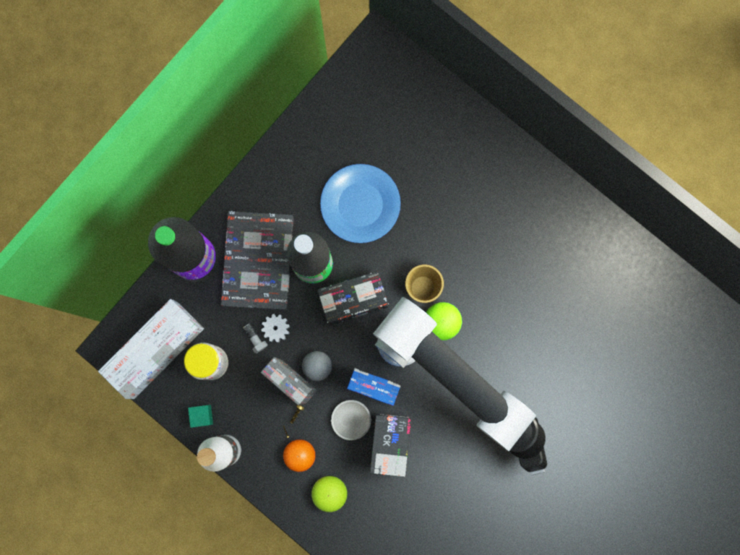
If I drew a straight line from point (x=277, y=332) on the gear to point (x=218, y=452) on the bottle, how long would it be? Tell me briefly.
About 0.29 m apart.
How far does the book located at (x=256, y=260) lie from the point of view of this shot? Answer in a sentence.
It's 2.05 m away.
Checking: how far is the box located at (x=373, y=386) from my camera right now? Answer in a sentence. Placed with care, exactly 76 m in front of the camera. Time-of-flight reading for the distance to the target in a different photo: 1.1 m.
About 1.87 m, going by the photo. Is 76 m a typo?
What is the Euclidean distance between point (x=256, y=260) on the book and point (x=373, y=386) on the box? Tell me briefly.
Roughly 0.37 m in a straight line.
